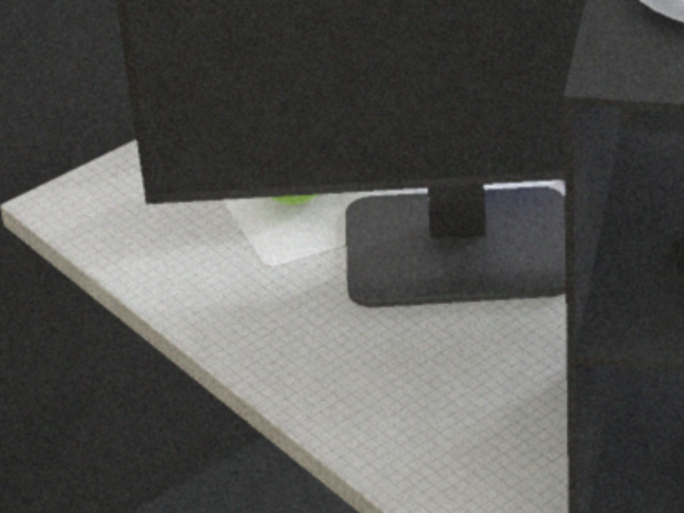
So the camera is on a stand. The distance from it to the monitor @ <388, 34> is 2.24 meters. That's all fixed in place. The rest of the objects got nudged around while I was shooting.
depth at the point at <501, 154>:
2.32 meters
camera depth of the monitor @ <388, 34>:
2.24 meters
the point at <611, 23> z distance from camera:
1.8 meters
